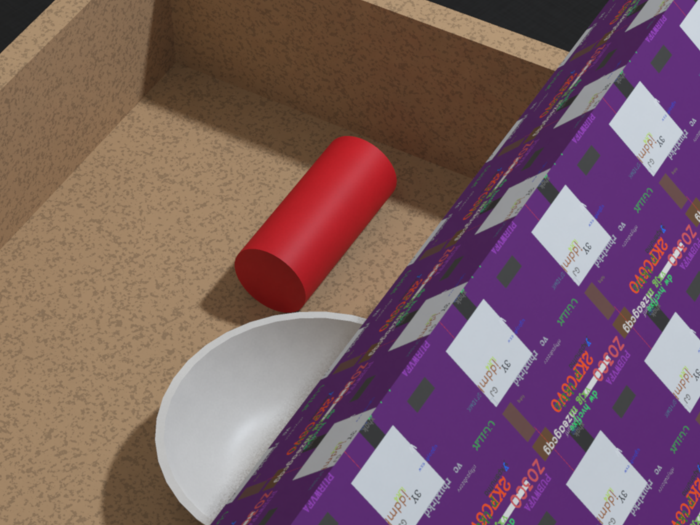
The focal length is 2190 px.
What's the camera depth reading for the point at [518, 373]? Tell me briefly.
Roughly 604 mm from the viewpoint.
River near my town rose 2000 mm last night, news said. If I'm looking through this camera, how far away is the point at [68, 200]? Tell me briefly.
Somewhere near 871 mm.
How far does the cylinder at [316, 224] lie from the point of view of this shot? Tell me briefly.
It's roughly 820 mm from the lens.
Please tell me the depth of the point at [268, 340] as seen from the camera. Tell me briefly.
788 mm from the camera.
